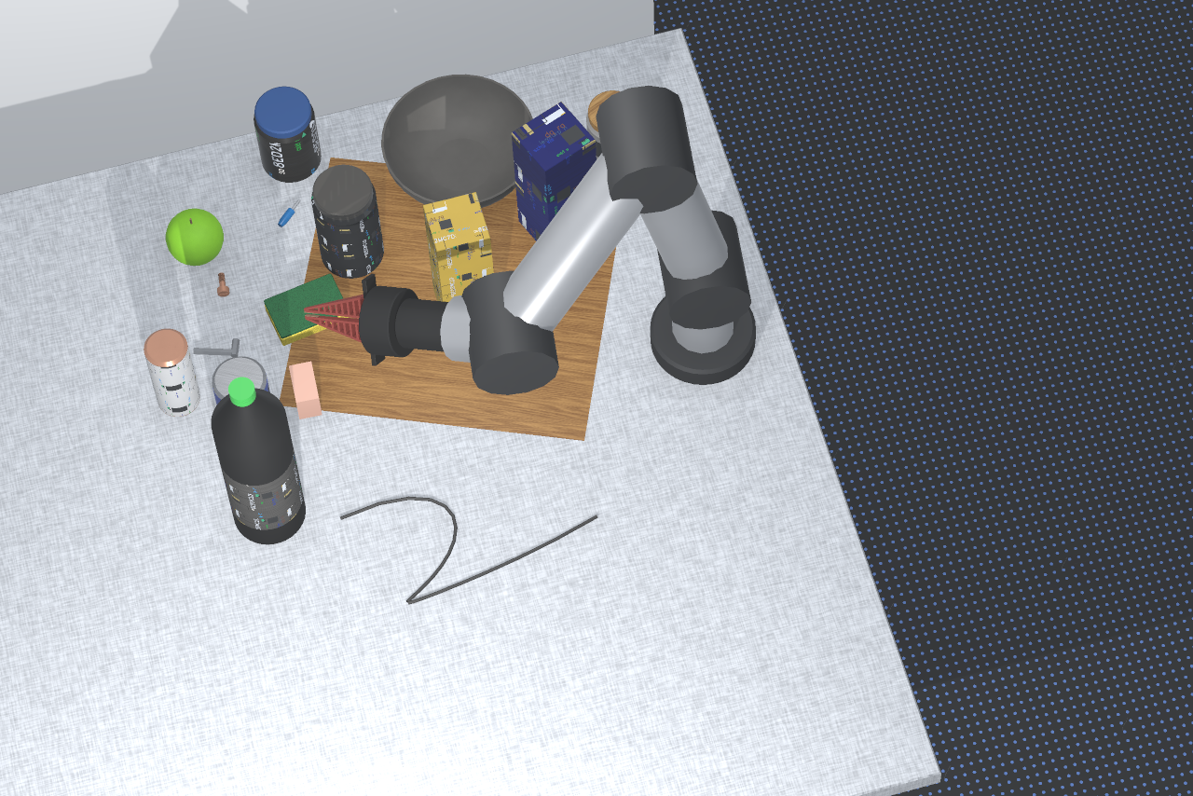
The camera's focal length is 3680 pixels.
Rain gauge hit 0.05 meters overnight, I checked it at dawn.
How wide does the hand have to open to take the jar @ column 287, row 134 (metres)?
I'd put it at 0.07 meters.
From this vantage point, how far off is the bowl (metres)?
4.7 meters, roughly.
